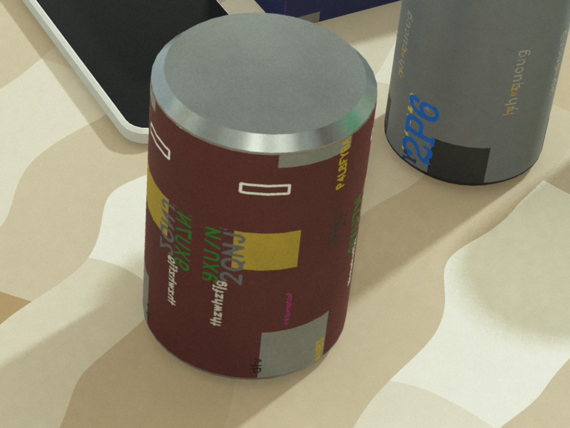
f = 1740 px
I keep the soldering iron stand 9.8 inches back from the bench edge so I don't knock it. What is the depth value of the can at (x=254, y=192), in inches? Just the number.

21.6

